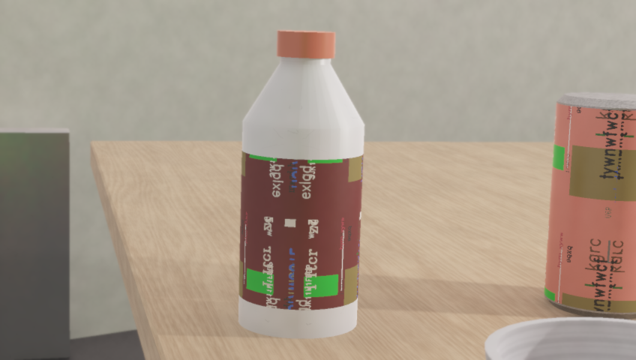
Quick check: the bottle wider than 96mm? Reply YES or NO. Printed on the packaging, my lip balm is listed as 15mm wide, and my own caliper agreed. NO
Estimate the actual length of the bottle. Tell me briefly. close to 155mm
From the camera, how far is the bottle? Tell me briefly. Looks like 551mm.
